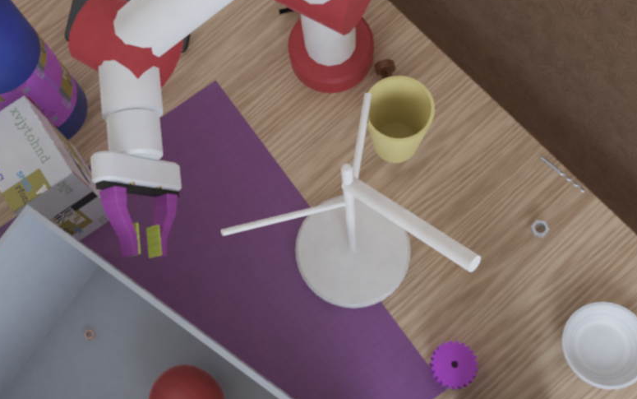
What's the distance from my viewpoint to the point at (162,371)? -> 35.8 in
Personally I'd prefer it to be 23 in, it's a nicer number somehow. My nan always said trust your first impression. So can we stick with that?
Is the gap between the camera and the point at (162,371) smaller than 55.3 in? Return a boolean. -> True
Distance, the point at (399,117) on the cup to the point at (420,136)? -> 3.4 in
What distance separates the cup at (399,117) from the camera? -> 36 in
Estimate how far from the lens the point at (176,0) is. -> 28.2 in
